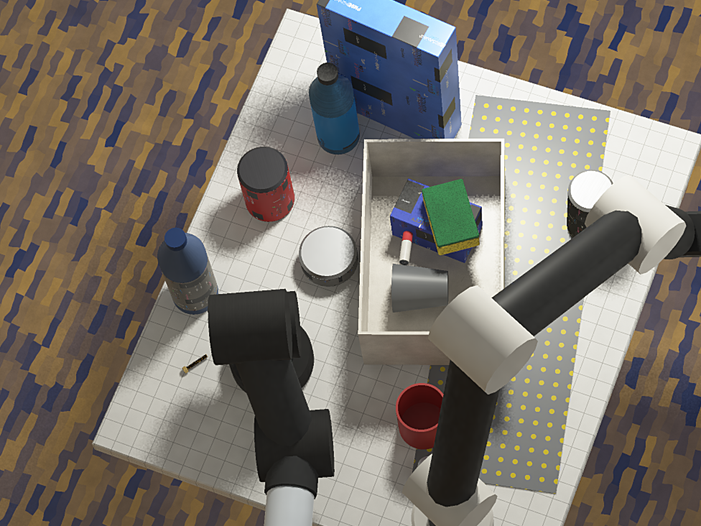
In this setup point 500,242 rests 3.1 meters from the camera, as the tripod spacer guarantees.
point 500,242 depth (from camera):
3.1 meters
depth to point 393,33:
3 meters
